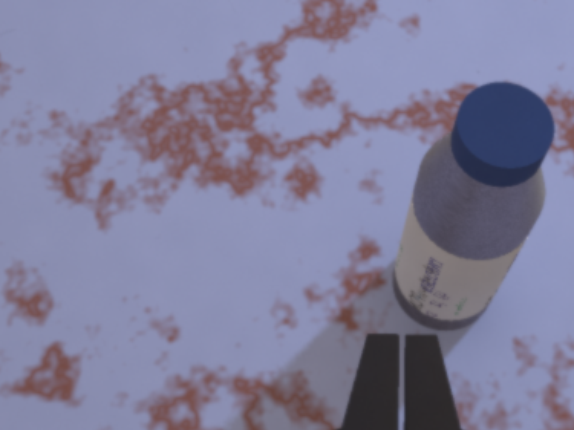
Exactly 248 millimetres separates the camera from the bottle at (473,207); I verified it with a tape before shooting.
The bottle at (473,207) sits 248 millimetres from the camera.
